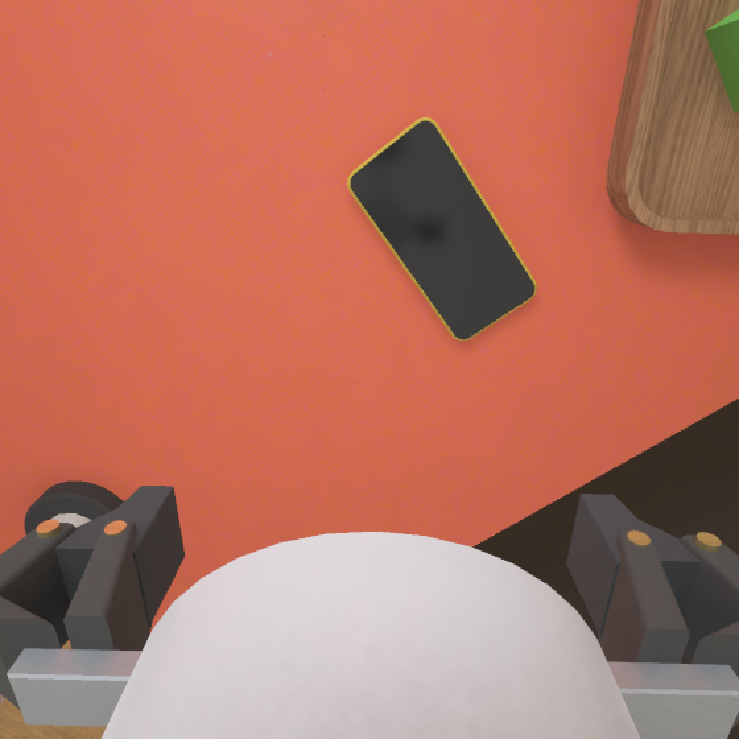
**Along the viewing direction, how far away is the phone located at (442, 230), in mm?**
363 mm

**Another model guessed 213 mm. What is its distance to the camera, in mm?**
363 mm

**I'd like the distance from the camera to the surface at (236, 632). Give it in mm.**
65 mm

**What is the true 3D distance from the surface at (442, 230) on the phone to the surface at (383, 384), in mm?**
128 mm

